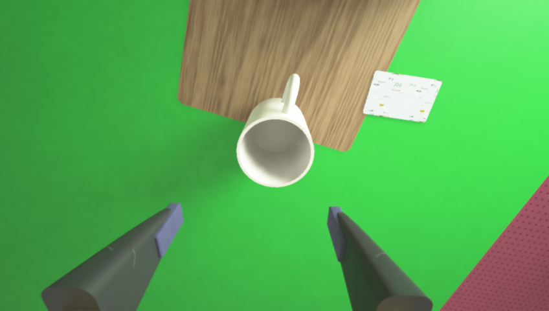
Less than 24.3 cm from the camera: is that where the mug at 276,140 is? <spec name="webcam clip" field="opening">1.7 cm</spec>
Nope.
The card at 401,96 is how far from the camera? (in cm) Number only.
29.7
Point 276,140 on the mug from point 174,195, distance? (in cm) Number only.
18.8
